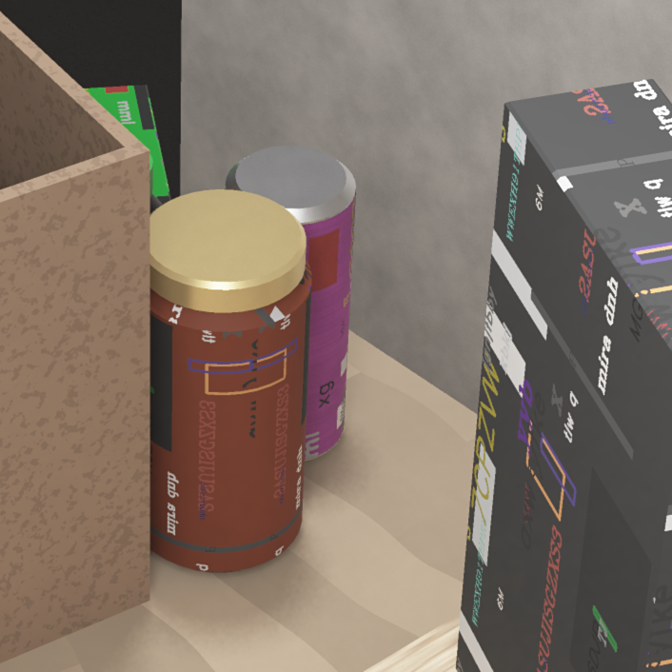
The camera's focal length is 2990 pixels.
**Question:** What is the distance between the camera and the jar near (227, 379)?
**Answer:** 115.3 centimeters.

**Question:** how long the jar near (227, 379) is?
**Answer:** 15.8 centimeters.

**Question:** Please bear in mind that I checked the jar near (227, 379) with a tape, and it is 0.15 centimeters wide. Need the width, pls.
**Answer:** Roughly 6.3 centimeters. The 0.15 centimeters figure must have the wrong number or unit.

